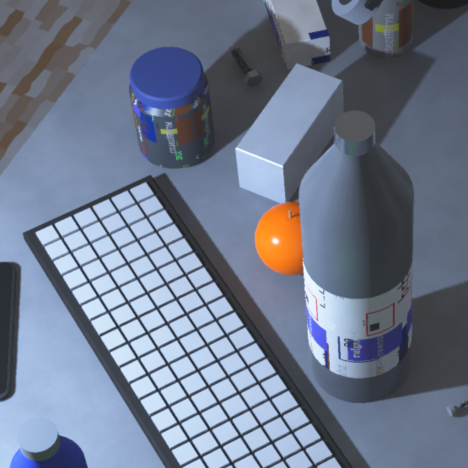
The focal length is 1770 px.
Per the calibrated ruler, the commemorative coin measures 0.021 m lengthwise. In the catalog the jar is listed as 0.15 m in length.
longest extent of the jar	0.15 m
